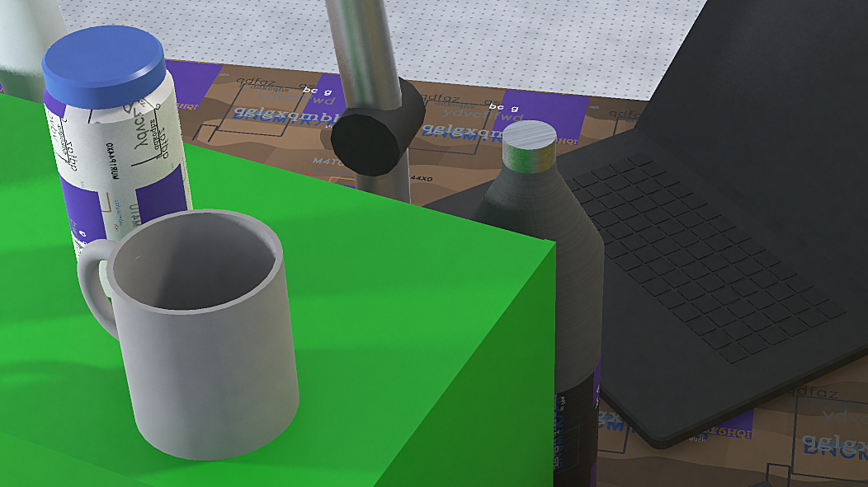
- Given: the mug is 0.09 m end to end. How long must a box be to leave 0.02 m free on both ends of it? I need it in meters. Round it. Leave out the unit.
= 0.13
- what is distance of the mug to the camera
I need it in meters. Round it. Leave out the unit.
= 0.57
